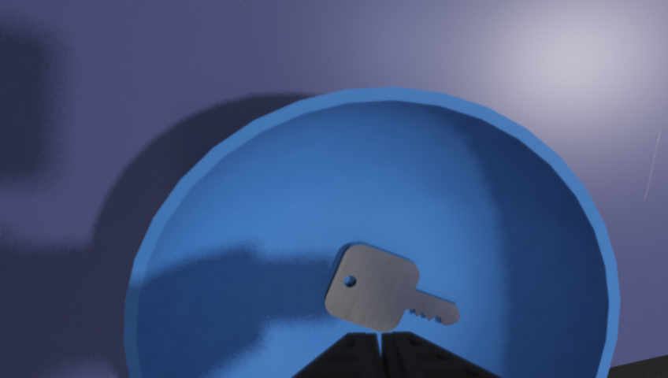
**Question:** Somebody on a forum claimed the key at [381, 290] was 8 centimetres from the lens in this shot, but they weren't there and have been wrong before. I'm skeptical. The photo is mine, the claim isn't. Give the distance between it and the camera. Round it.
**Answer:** 15 centimetres.

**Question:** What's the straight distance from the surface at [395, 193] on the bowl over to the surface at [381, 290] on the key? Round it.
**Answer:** 3 centimetres.

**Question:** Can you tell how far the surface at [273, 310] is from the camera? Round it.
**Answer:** 15 centimetres.

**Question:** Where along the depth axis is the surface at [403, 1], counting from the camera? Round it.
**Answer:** 14 centimetres.

